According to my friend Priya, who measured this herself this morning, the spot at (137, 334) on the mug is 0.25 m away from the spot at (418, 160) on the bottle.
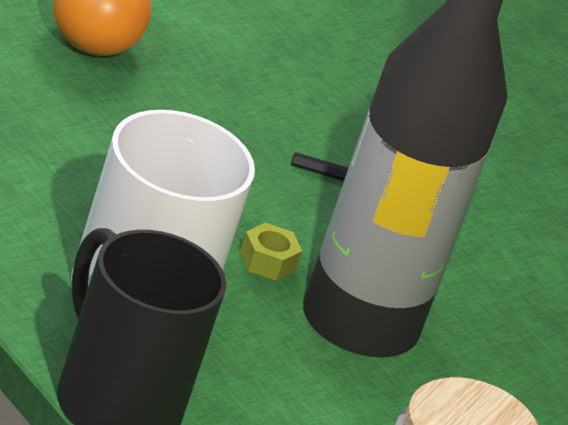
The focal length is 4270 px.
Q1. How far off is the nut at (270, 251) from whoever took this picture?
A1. 3.11 m.

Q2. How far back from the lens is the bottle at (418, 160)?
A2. Depth: 2.97 m.

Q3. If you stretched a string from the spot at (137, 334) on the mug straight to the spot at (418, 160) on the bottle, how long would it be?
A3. The answer is 0.25 m.

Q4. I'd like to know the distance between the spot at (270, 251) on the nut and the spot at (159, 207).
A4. Straight line: 0.17 m.

